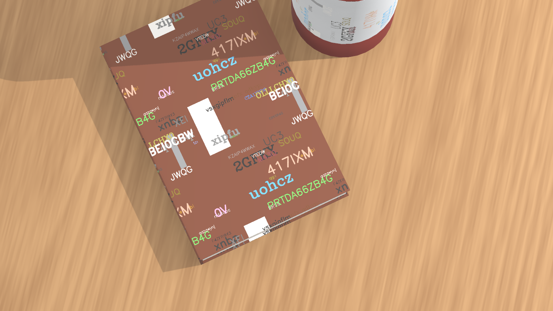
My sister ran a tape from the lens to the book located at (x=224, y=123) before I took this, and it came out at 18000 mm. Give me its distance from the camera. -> About 1176 mm, going by the photo. Is 18000 mm a typo?
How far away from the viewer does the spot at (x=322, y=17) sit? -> 1116 mm
